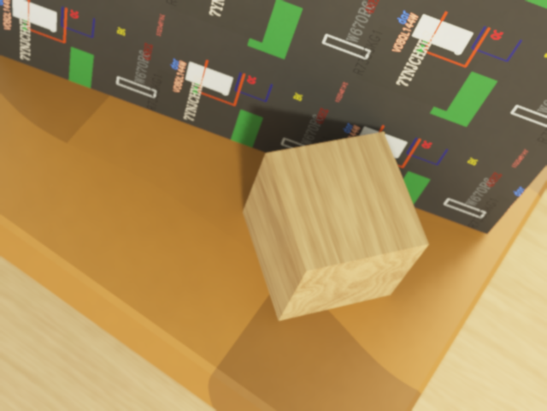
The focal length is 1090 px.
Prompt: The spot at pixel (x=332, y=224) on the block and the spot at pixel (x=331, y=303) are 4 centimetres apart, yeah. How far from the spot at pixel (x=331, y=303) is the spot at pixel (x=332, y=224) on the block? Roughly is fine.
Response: 4 centimetres

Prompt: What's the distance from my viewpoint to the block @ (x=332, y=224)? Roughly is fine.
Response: 35 centimetres

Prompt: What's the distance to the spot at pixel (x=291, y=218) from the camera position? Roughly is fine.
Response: 35 centimetres

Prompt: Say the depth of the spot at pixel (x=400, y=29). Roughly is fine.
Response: 33 centimetres

